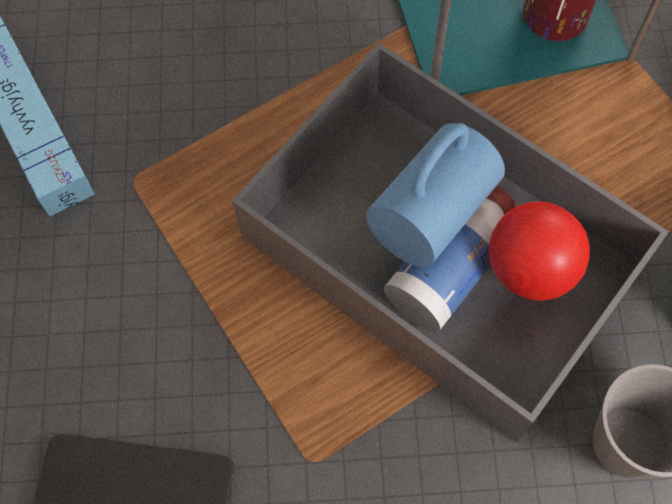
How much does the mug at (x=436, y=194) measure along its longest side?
About 119 millimetres, I think.
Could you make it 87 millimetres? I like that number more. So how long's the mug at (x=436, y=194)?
That's around 119 millimetres.
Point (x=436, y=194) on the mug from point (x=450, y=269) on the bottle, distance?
About 74 millimetres apart.
